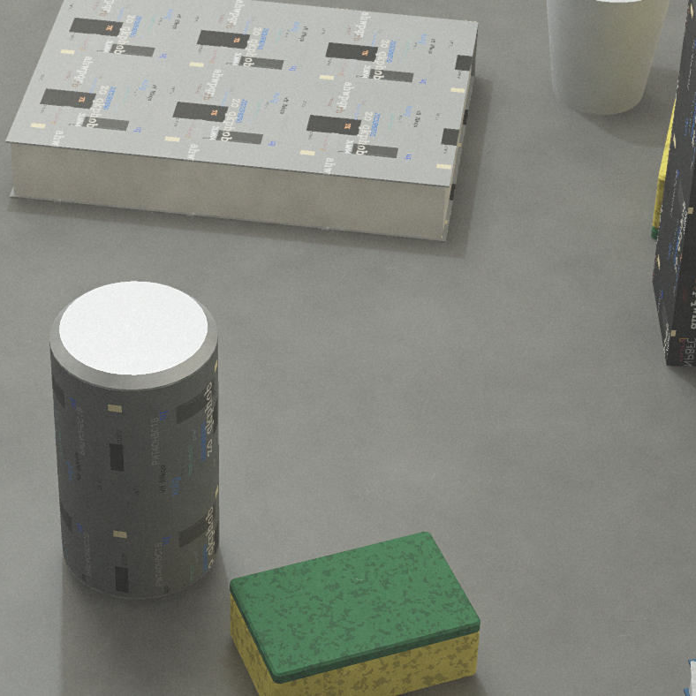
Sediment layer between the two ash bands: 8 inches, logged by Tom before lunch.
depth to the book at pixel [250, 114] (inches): 50
